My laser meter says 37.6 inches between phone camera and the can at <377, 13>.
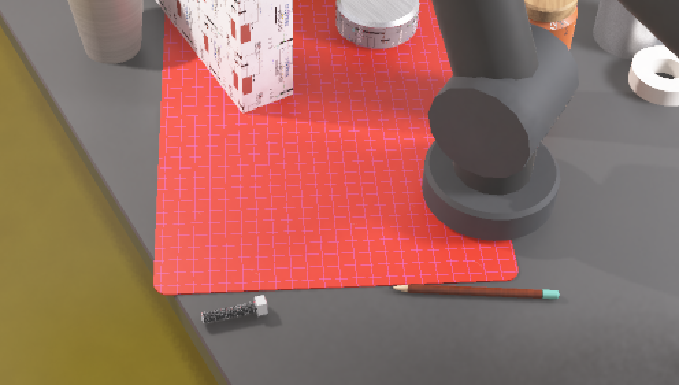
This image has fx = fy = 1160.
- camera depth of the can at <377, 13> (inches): 37.6
